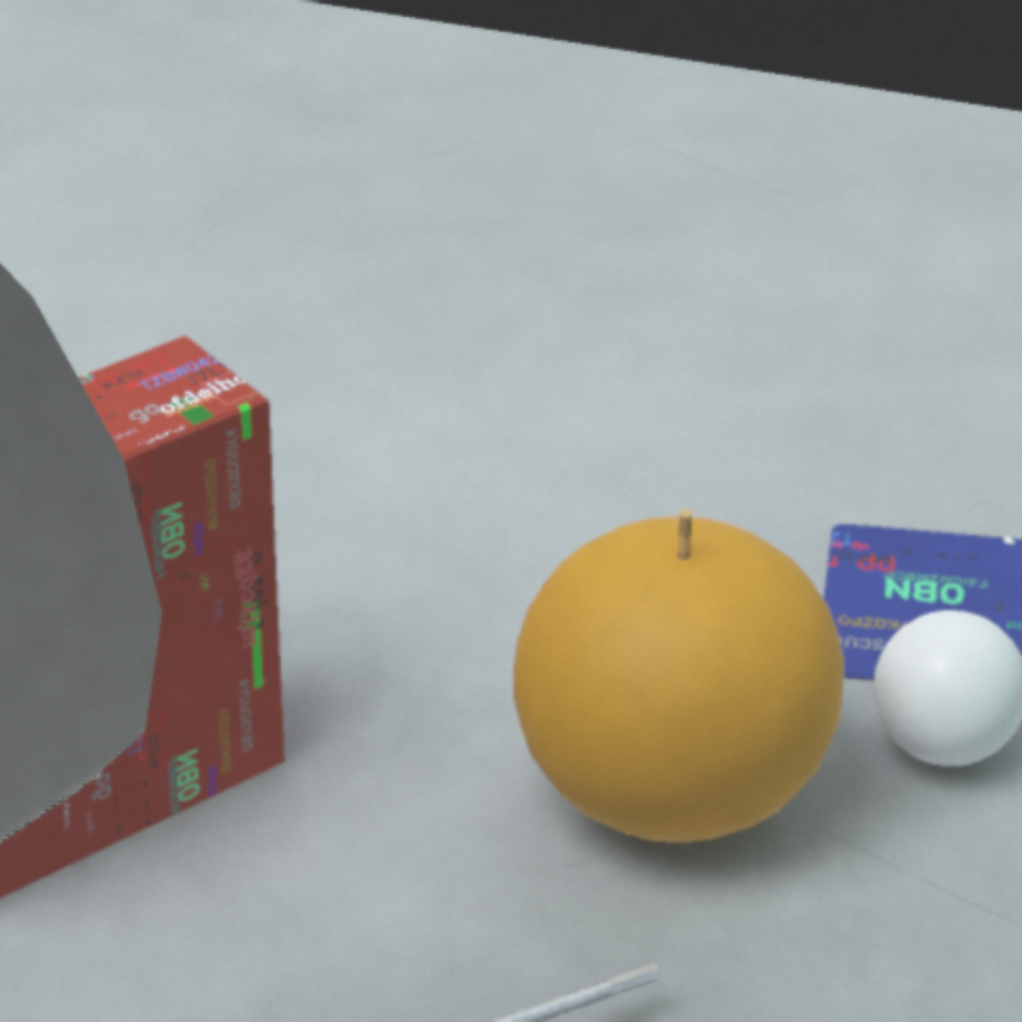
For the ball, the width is 1.2 inches.
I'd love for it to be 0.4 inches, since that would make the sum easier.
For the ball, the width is 1.2 inches.
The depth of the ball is 27.4 inches.
